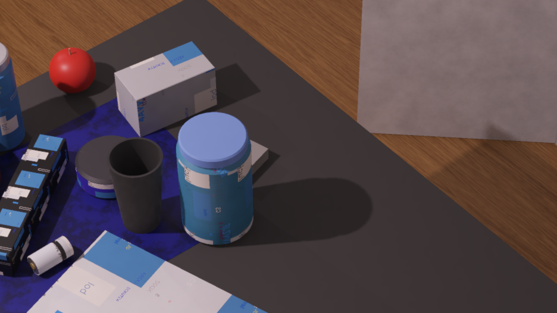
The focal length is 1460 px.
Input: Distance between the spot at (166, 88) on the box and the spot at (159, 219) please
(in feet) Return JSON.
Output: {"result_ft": 0.6}
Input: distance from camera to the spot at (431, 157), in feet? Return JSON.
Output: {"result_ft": 9.6}
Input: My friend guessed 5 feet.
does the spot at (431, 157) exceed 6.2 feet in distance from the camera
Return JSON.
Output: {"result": true}
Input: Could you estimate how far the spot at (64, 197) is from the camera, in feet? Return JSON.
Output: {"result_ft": 6}
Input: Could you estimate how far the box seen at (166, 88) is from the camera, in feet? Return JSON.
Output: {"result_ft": 6.2}
